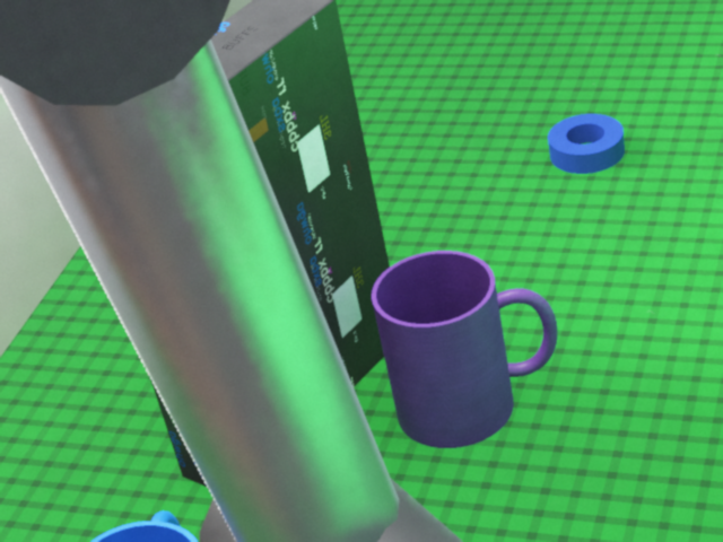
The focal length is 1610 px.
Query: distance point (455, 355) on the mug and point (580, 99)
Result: 451 mm.
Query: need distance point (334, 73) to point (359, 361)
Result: 222 mm.
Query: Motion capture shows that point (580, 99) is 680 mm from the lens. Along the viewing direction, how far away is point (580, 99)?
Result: 680 mm.
